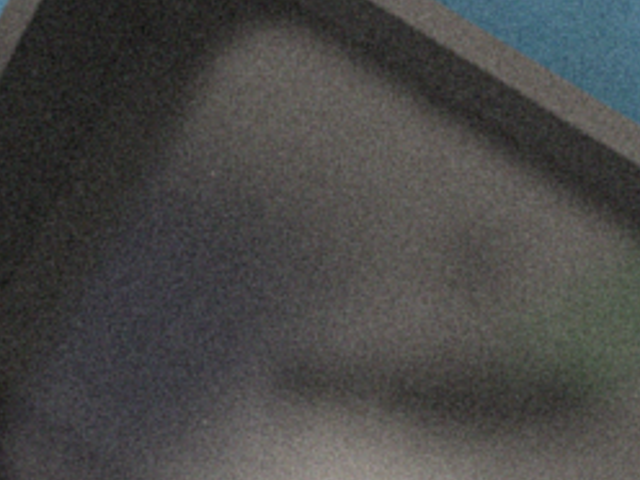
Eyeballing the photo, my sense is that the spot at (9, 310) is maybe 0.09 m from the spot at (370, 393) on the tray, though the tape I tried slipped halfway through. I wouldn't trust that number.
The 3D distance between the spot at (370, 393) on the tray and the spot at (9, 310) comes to 0.109 m.
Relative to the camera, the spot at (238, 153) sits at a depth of 0.185 m.
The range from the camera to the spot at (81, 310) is 0.194 m.
